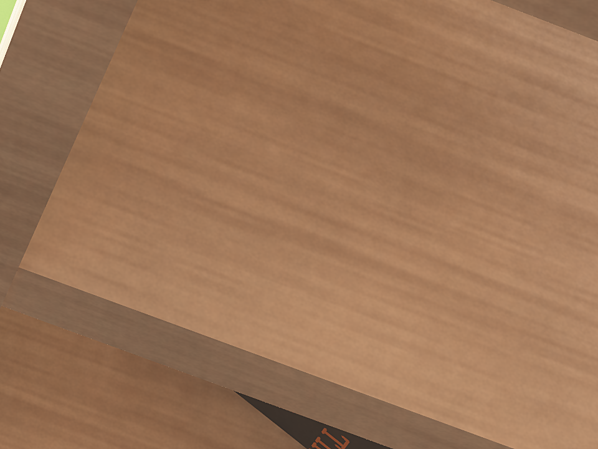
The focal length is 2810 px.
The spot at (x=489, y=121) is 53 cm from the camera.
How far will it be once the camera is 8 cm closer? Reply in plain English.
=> That would be 45 cm.
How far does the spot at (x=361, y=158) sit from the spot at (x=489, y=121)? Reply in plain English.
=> It comes to 3 cm.
